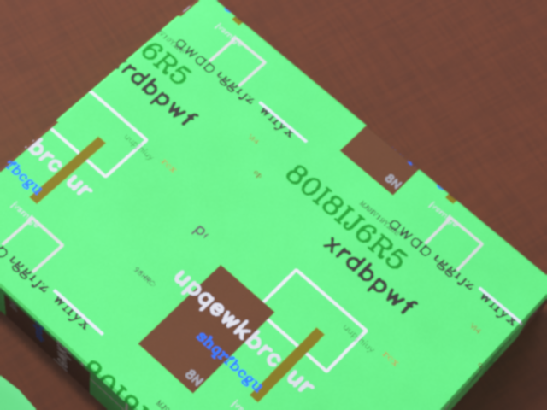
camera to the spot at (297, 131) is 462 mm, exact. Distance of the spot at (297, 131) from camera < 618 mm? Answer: yep
